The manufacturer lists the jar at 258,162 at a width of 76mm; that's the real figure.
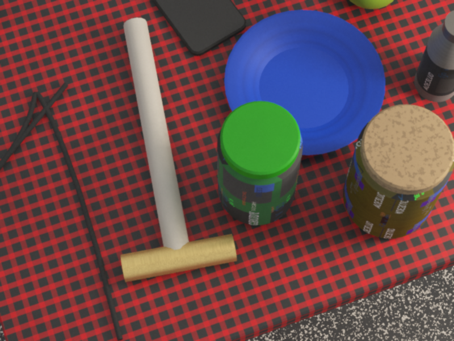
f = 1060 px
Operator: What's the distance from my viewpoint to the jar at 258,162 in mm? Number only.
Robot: 950
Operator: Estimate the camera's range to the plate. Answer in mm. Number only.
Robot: 1134
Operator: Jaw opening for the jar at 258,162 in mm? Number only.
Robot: 76
